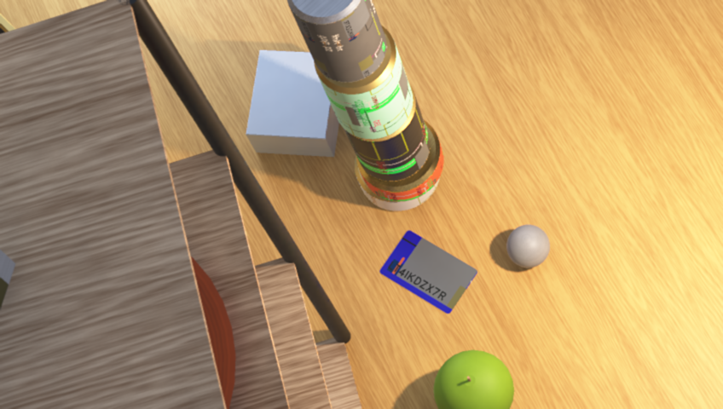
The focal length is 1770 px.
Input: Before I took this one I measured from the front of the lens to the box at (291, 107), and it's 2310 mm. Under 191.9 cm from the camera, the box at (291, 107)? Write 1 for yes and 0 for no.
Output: 0
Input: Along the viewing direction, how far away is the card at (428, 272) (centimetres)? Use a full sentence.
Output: The range from the camera to the card at (428, 272) is 226.2 cm.
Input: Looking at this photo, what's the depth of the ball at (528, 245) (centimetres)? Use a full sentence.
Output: Along the camera's viewing axis, the ball at (528, 245) is 219.6 cm out.
